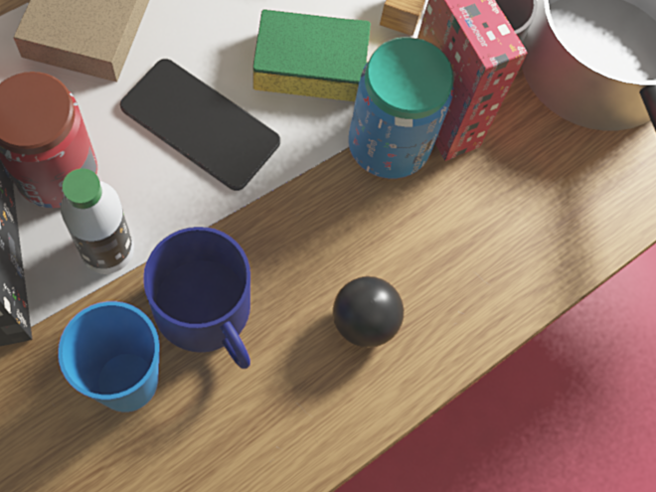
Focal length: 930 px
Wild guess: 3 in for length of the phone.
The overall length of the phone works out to 6 in.
